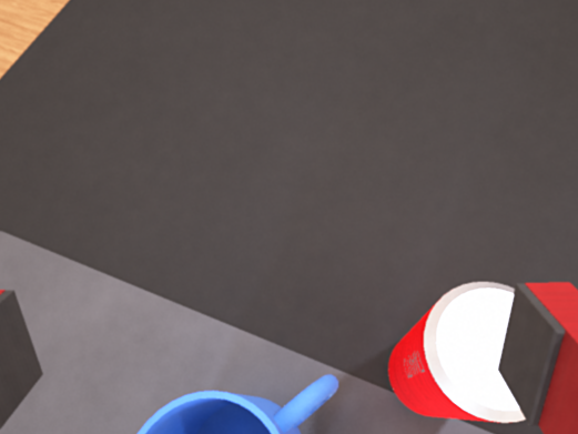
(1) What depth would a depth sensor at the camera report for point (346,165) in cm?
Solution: 35.3
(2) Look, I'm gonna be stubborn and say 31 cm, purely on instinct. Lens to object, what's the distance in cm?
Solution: 35.3
